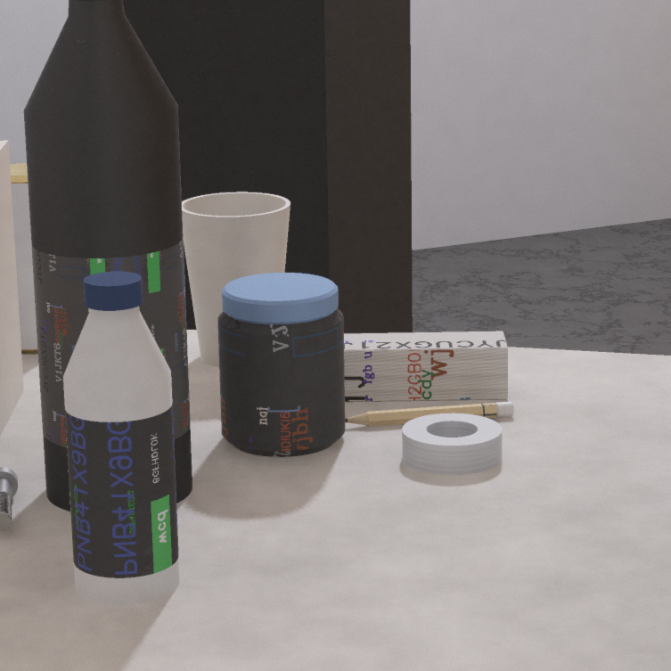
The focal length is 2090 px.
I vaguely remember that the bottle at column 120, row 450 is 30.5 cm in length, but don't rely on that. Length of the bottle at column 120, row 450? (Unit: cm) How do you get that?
Depth ≈ 108.4 cm
Opposite edges: (112, 271), (128, 603)
Apparent size = √((128 - 112)² + (603 - 271)²) = 332 px
Physical size = depth · apparent size / focal length = 108.4 · 332 / 2090 = 17.2 cm
